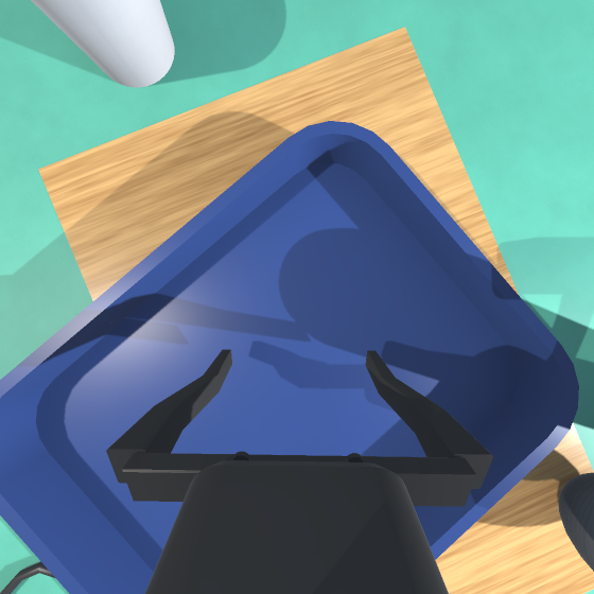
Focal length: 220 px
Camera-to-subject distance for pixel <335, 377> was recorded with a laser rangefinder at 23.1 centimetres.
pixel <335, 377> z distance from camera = 23.1 centimetres
